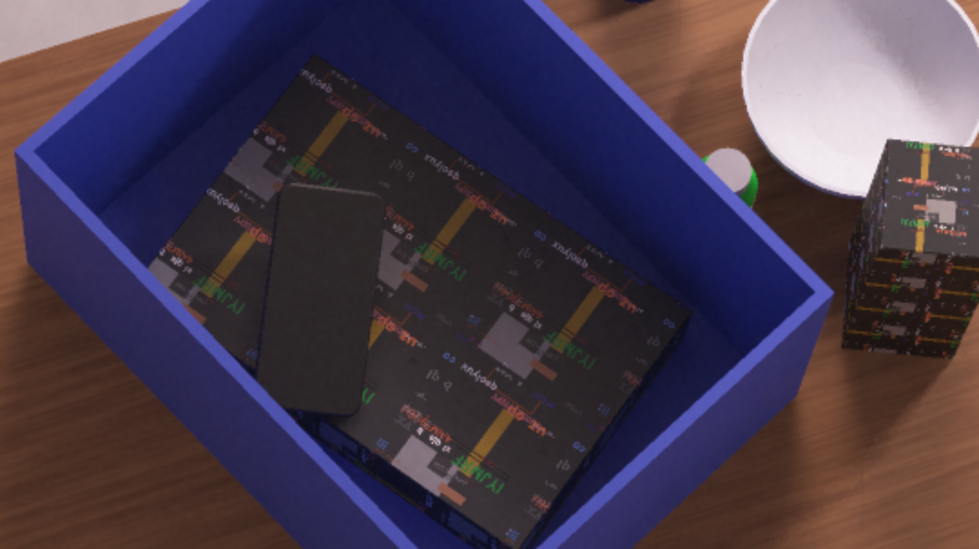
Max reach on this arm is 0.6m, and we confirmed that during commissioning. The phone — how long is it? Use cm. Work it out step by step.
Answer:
Depth ≈ 324.8 cm
Endpoints: (304, 412), (333, 189)
Size in the image = sqrt((333 - 304)^2 + (412 - 189)^2) = 225 px
Focal length ≈ 5220 px
True size = depth * size in the image / focal length = 324.8 * 225 / 5220 = 14.0 cm
